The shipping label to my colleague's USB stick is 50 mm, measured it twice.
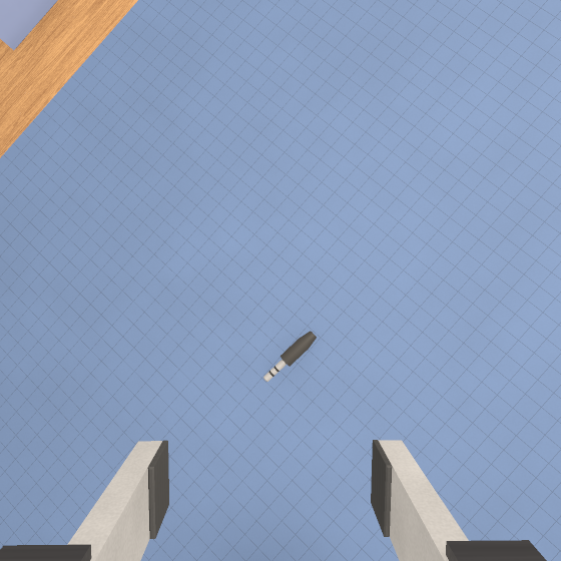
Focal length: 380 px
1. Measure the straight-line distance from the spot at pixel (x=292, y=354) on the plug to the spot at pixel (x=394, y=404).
57 mm
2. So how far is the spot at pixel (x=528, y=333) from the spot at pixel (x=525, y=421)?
42 mm
